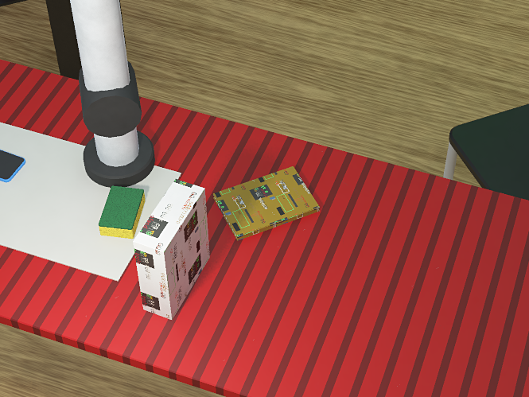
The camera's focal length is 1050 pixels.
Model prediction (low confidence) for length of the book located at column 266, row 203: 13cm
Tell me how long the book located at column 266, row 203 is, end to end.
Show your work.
Depth ≈ 208.3 cm
Opposite edges: (224, 217), (306, 187)
Span in the image = √((306 - 224)² + (217 - 187)²) = 87 px
Actual span = depth × span in the image / focal length = 208.3 × 87 / 1050 = 17.3 cm
